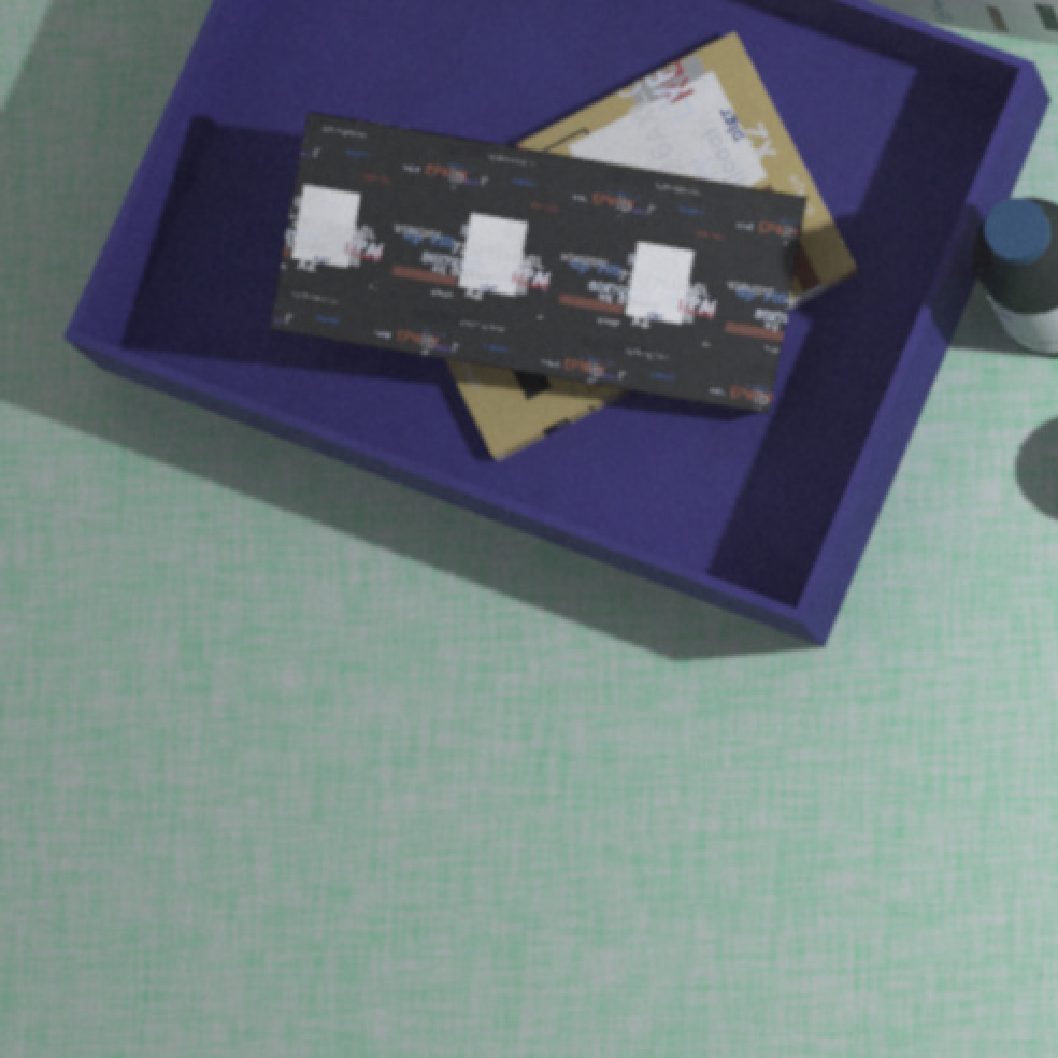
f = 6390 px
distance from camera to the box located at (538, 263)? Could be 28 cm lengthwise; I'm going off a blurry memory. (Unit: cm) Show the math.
Real size: about 25.0 cm
Edge pixels: (288, 219), (788, 305)
Apparent size = sqrt((788 - 288)^2 + (305 - 219)^2) = 507 px
Distance from the camera = focal length * real size / apparent size = 6390 * 25.0 / 507 = 315.1 cm
